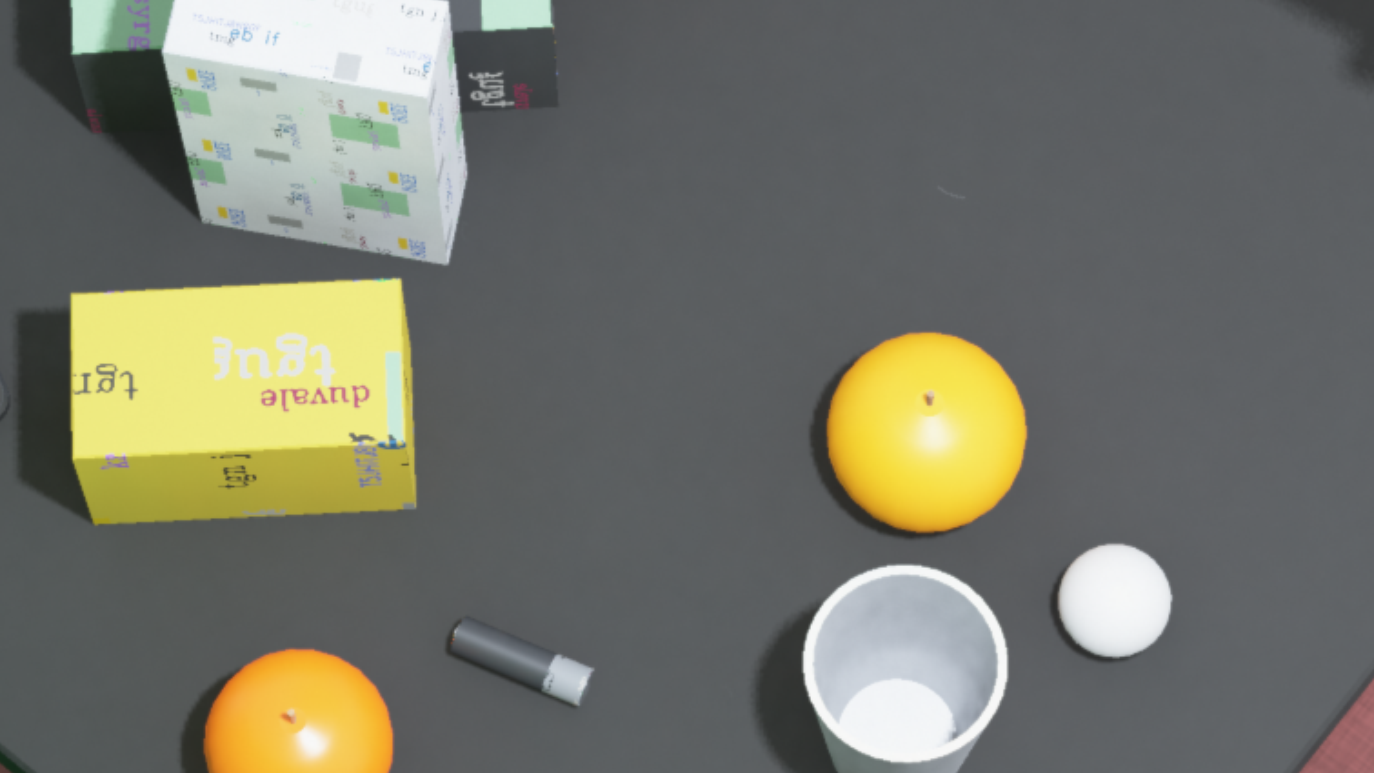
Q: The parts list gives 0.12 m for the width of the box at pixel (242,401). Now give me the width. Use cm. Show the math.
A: Physical size ≈ 12.0 cm (your figure)
No estimate is needed, so the answer is 12.0 cm.
